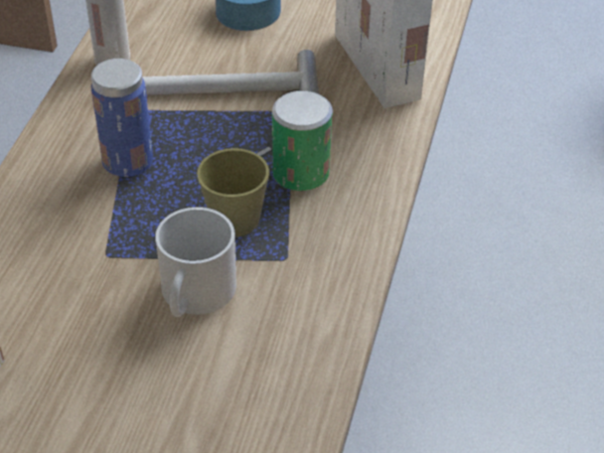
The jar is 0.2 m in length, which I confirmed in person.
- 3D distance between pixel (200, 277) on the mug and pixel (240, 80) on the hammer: 0.54 m
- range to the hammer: 2.08 m
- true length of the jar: 0.2 m
